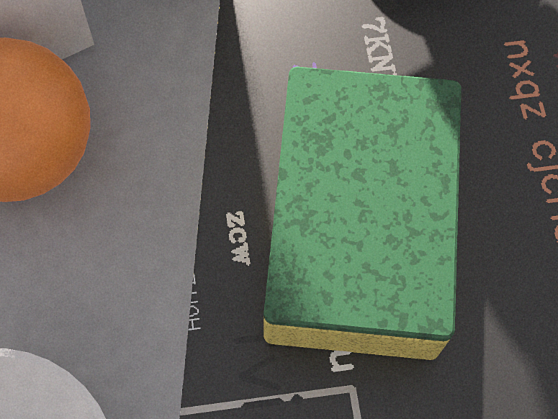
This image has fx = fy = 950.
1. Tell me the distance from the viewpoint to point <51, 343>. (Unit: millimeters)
approximately 373 mm
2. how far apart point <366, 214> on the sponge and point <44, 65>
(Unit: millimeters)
approximately 134 mm
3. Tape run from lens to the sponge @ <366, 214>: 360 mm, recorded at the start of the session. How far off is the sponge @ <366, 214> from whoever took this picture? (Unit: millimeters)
360 mm
